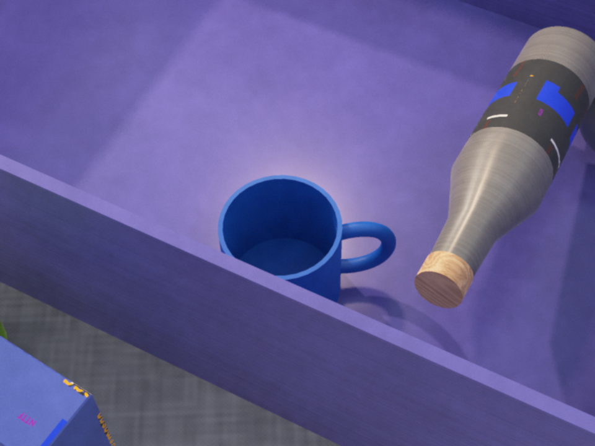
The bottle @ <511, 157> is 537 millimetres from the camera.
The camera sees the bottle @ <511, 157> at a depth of 537 millimetres.
